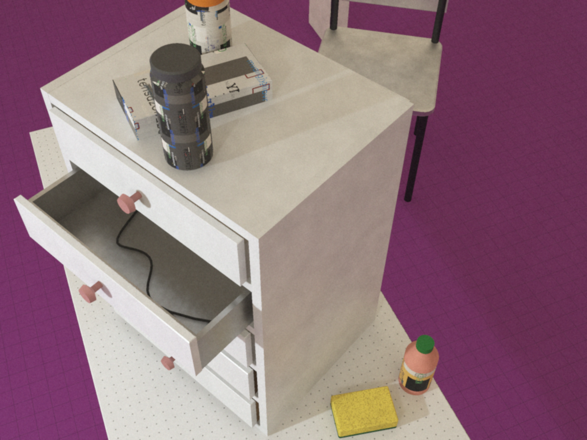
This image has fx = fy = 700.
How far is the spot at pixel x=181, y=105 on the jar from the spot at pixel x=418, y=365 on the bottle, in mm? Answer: 655 mm
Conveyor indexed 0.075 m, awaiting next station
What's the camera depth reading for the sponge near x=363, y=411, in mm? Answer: 1222 mm
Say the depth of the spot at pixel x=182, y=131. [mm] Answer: 820 mm
